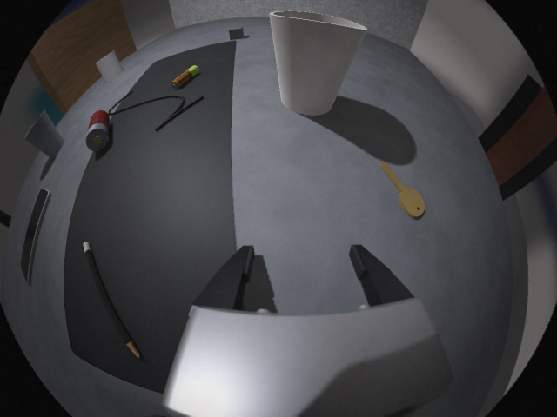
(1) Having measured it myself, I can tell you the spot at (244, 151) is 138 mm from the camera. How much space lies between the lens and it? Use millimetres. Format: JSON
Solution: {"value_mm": 138}
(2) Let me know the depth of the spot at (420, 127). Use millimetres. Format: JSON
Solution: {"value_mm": 168}
